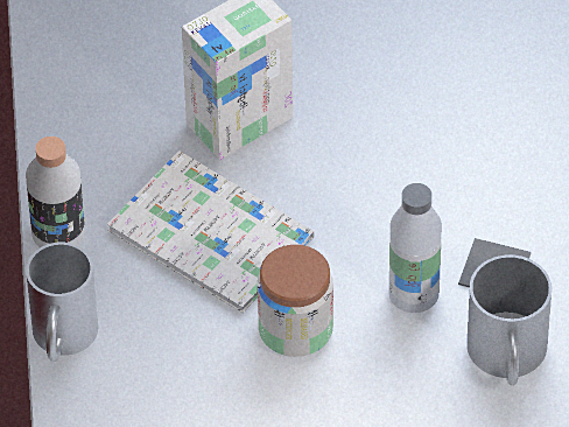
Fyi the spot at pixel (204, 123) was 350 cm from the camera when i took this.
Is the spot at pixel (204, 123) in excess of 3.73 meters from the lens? No.
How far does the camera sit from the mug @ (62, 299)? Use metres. 3.32
